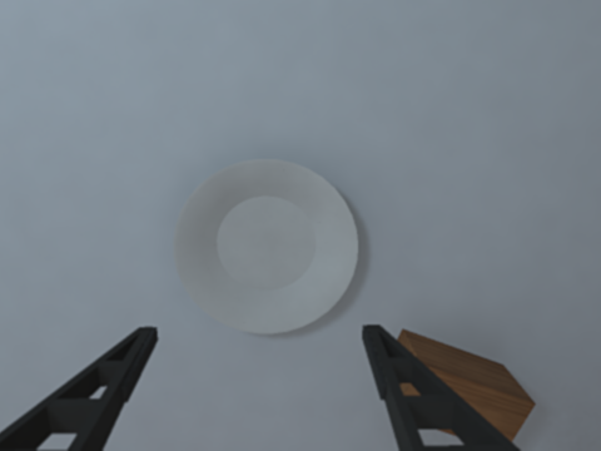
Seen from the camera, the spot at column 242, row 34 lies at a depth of 34.2 cm.
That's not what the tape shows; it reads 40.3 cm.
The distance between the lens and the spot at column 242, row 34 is 40.3 cm.
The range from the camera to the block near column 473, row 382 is 43.6 cm.
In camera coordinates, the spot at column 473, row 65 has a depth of 42.1 cm.
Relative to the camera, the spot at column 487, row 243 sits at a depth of 46.9 cm.
